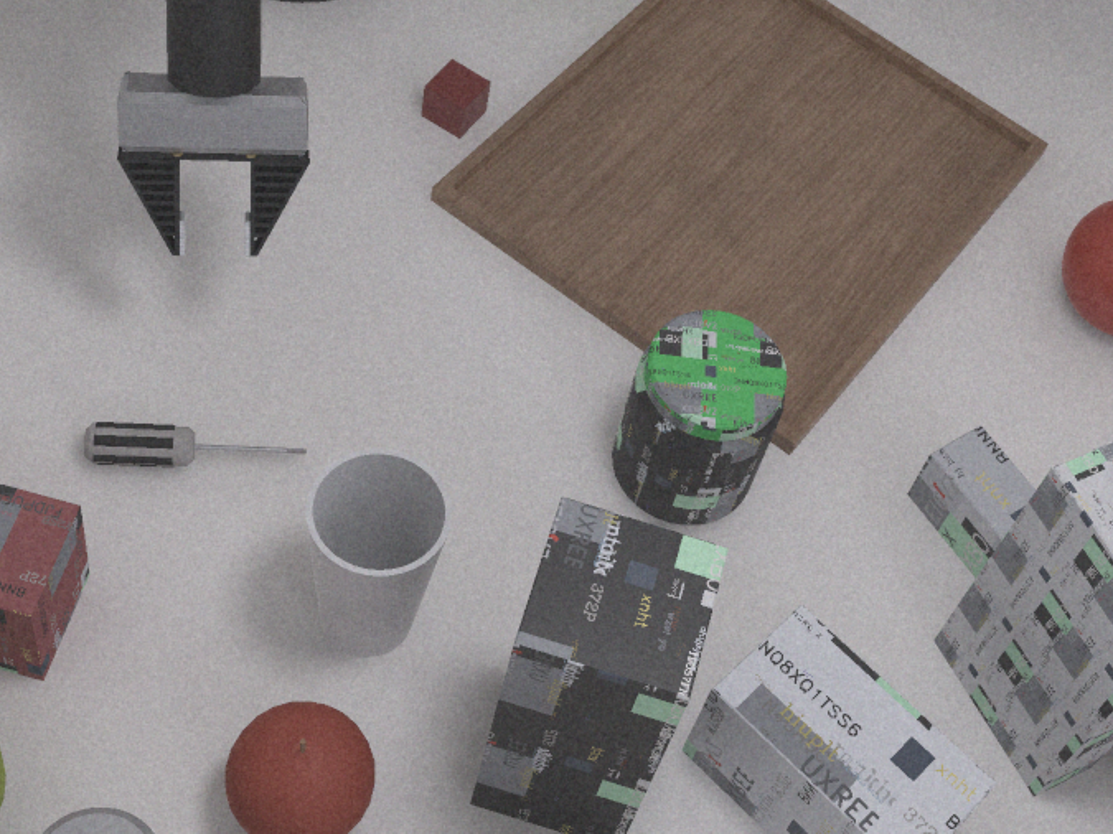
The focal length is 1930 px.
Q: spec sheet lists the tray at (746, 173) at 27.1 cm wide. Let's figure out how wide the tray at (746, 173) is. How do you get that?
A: Real size = 27.1 cm (your figure)
There's nothing to calculate: the width is 27.1 cm.
